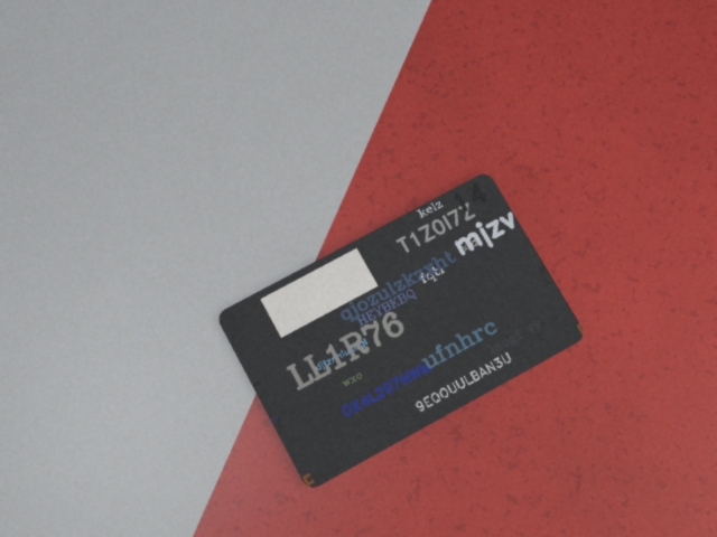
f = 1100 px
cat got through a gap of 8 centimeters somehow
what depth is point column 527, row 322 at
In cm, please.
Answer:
Roughly 30 centimeters from the viewpoint.
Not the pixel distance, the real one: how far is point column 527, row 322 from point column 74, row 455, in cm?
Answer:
approx 13 centimeters
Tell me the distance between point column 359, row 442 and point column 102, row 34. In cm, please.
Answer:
~14 centimeters
